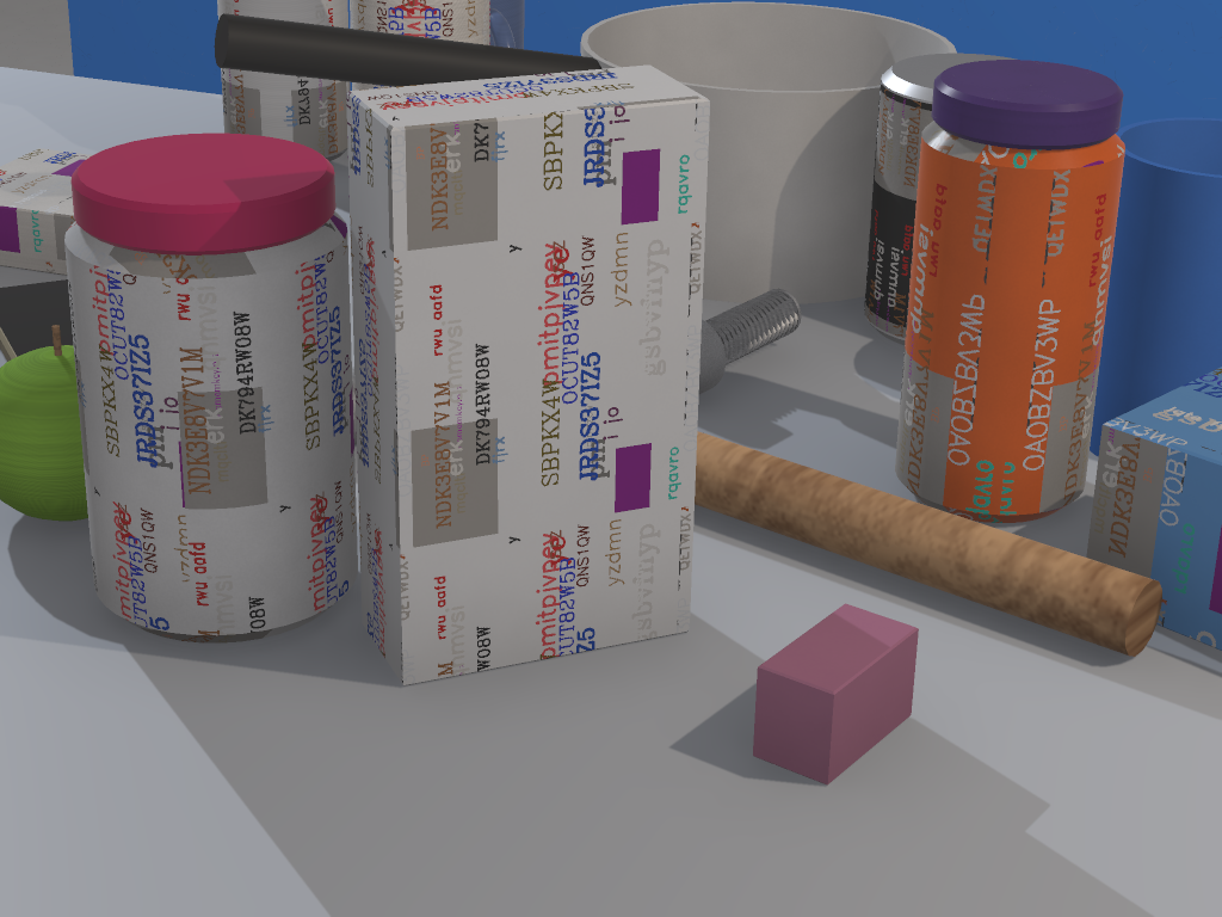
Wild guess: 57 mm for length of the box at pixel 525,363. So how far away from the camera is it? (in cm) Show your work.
Real span ~ 17.5 cm
Endpoints: (527, 75), (544, 658)
Span in pixels = sqrt((544 - 527)**2 + (658 - 75)**2) = 583 px
Focal length ~ 2200 px
Distance from the camera = focal length * real span / span in pixels = 2200 * 17.5 / 583 = 66.0 cm
